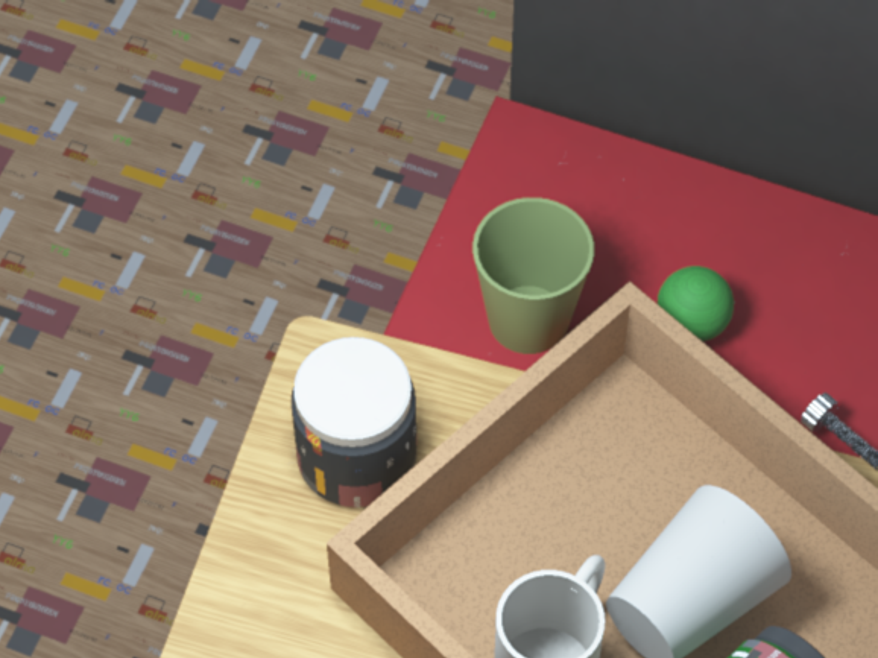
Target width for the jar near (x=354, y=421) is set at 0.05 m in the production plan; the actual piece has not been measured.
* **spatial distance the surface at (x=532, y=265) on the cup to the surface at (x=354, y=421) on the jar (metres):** 0.23
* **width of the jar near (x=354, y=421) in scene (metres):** 0.08
